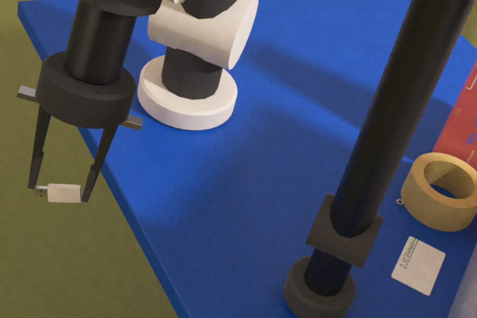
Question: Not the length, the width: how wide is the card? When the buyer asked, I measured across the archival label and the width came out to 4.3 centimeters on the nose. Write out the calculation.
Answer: Distance from the camera ≈ 107.8 cm
Edges: (400, 257), (437, 274)
Size in the image = √((437 − 400)² + (274 − 257)²) = 41 px
Focal length ≈ 820 px
Physical size = distance from the camera × size in the image / focal length = 107.8 × 41 / 820 = 5.4 cm
